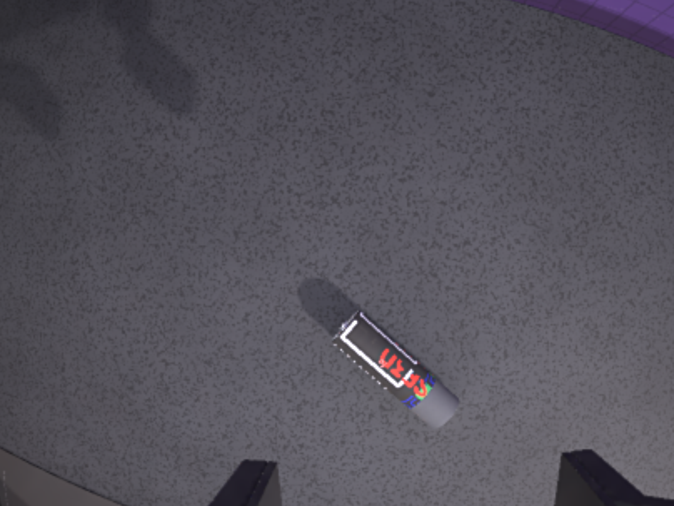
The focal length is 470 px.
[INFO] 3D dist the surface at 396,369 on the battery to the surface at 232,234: 4.4 inches.
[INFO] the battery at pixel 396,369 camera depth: 8.6 inches.
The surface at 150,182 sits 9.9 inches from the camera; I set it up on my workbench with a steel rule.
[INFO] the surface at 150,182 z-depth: 9.9 inches.
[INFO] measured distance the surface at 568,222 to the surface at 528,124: 2.3 inches.
